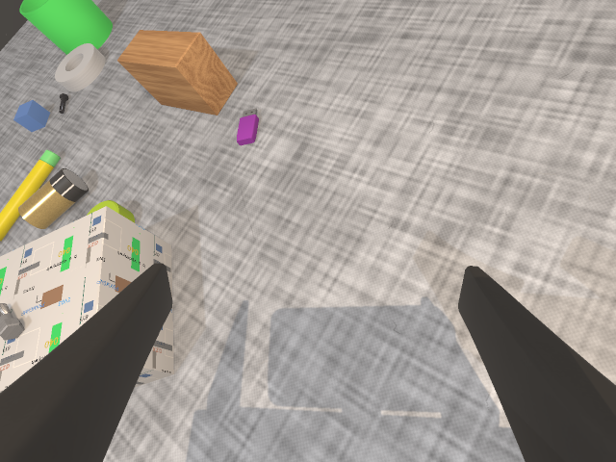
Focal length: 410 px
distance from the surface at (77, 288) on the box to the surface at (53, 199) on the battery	19.6 cm
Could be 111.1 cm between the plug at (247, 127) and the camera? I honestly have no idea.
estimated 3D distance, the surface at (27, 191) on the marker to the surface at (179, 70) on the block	25.5 cm
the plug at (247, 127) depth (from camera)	37.6 cm
